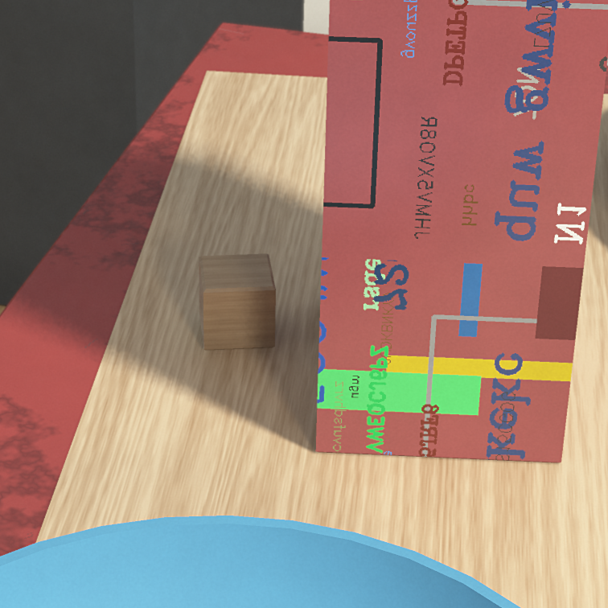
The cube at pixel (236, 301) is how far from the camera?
525 mm
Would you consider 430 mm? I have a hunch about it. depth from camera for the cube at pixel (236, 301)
525 mm
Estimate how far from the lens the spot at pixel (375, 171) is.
445 mm
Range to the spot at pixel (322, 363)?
475 mm
